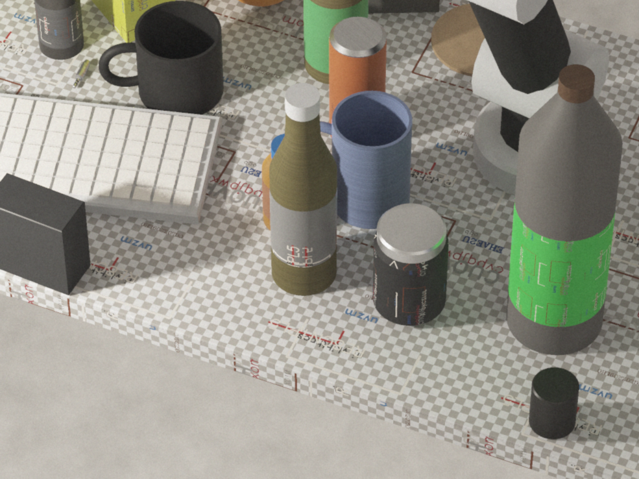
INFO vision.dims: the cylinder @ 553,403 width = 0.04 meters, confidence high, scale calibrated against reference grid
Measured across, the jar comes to 0.06 meters.
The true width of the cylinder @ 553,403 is 0.04 meters.
